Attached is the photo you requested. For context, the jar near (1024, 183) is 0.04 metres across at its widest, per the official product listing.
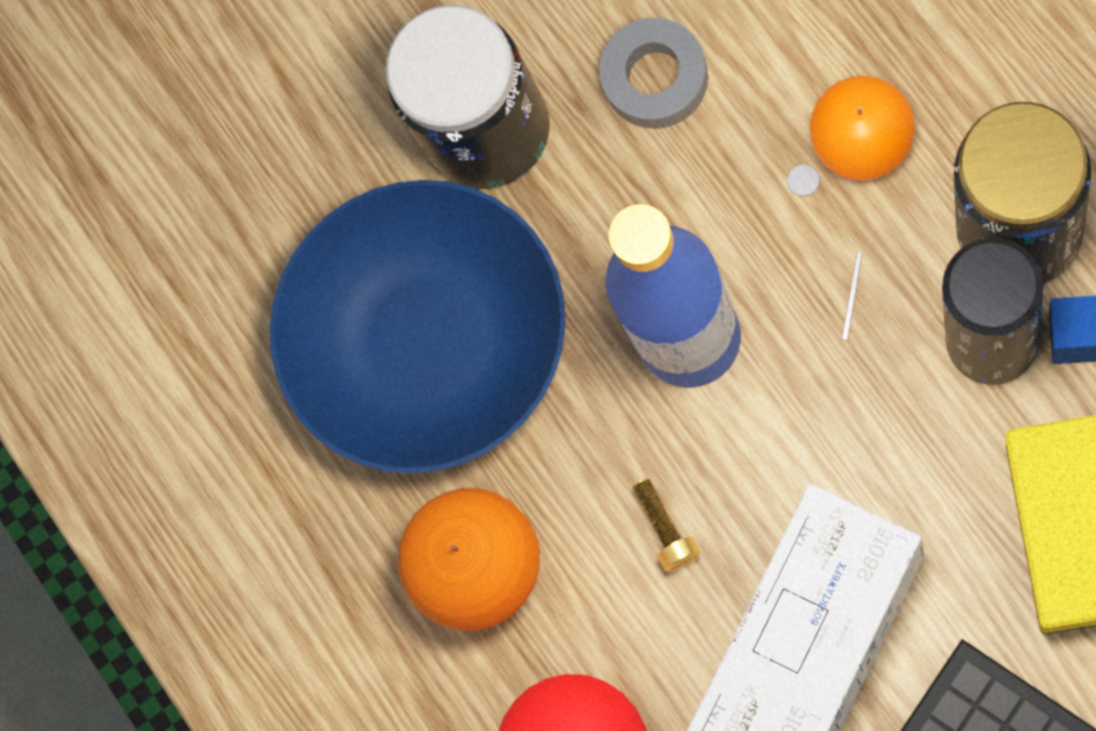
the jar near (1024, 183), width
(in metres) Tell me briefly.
From what you told me, 0.04 metres.
